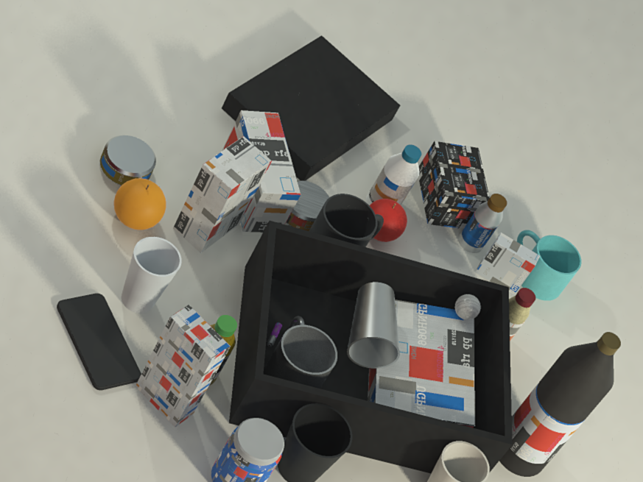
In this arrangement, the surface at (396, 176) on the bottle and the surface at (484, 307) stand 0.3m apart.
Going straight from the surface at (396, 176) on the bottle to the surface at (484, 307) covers 0.3m.
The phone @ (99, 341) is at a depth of 3m.
